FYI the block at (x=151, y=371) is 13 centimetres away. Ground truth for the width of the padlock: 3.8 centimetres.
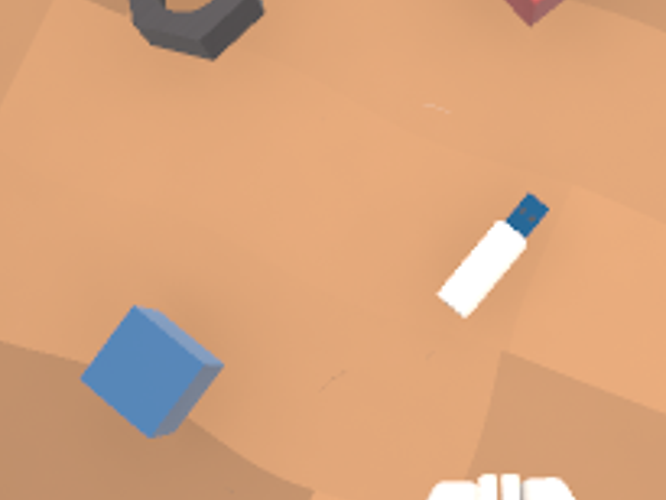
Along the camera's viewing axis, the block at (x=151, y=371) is 13 centimetres out.
